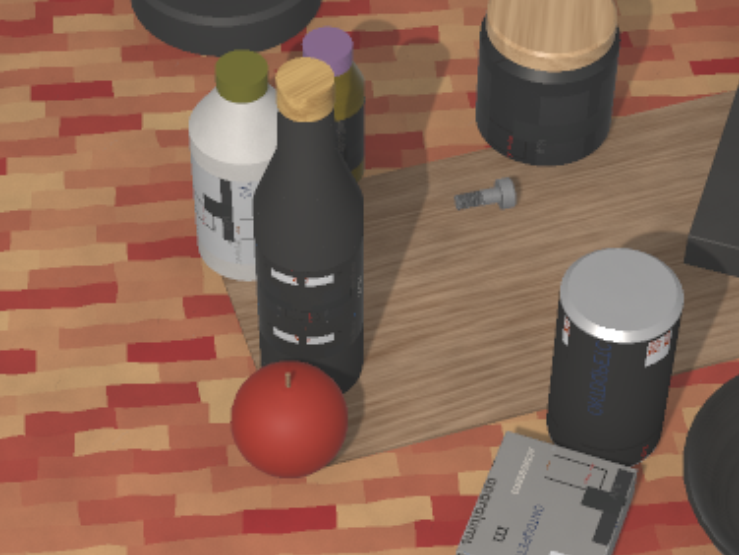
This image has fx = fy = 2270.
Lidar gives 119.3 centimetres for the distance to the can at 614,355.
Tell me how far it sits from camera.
119.3 centimetres
